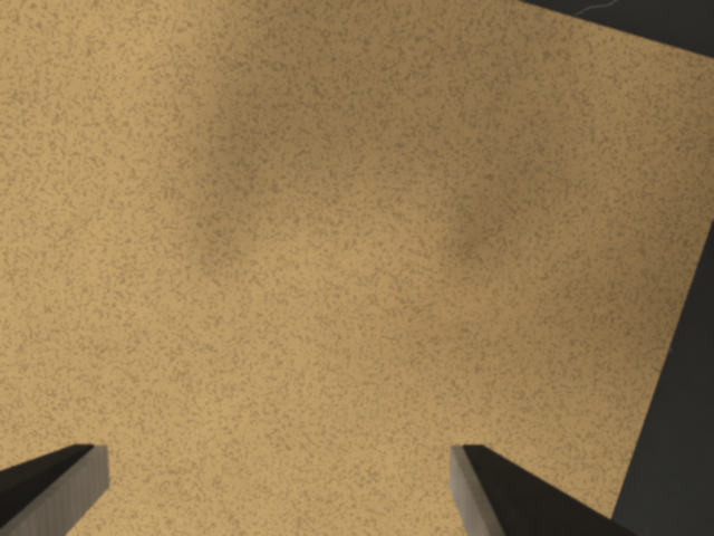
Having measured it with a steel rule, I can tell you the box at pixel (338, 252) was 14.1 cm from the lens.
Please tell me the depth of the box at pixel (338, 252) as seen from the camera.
That's 14.1 cm.
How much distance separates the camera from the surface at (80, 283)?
The camera is 14 cm from the surface at (80, 283).
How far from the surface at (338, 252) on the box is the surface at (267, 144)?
I get 4.1 cm.
